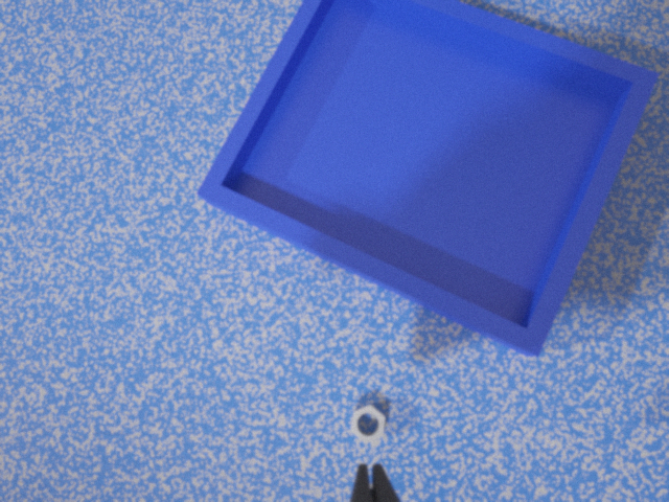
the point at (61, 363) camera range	167mm.
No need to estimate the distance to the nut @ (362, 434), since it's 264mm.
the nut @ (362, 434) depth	264mm.
